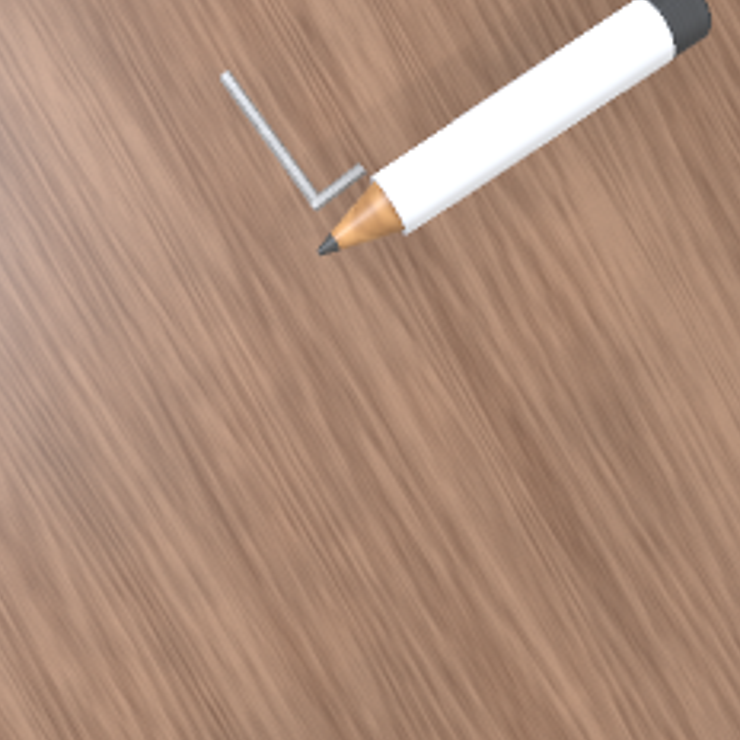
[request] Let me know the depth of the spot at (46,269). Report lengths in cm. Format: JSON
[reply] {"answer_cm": 31}
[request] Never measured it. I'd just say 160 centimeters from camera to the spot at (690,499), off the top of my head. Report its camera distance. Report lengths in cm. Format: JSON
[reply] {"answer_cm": 31.8}
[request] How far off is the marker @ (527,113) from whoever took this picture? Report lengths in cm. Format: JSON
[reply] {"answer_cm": 30}
